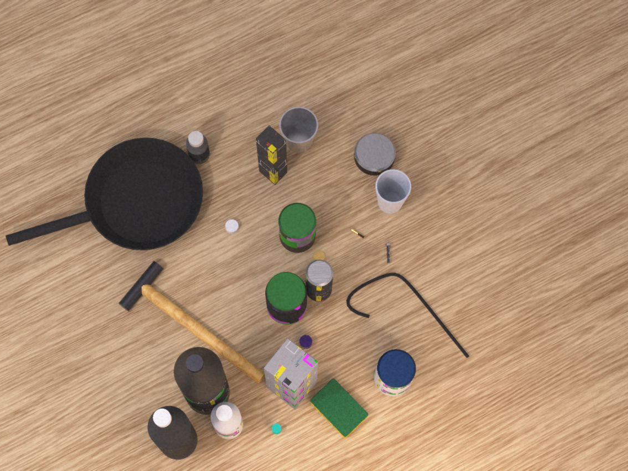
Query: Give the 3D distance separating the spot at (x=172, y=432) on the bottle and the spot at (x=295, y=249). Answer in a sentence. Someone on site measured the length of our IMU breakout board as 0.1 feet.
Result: As the crow flies, the spot at (x=172, y=432) on the bottle to the spot at (x=295, y=249) is 1.6 feet.
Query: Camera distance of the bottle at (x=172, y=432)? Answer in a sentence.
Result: Along the camera's viewing axis, the bottle at (x=172, y=432) is 7.5 feet out.
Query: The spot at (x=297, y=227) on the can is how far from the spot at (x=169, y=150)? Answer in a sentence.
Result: A string stretched from the spot at (x=297, y=227) on the can to the spot at (x=169, y=150) would measure 1.1 feet.
